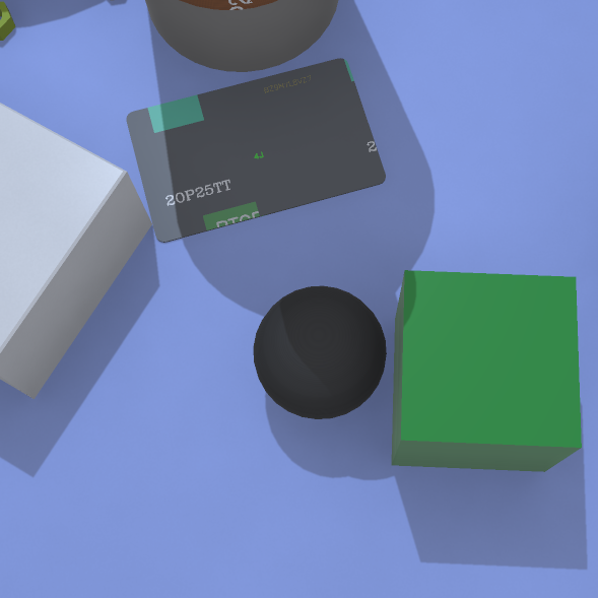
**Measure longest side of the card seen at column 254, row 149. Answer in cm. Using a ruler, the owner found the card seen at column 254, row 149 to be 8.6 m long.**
Roughly 8.6 centimeters. The 8.6 m figure must have the wrong number or unit.

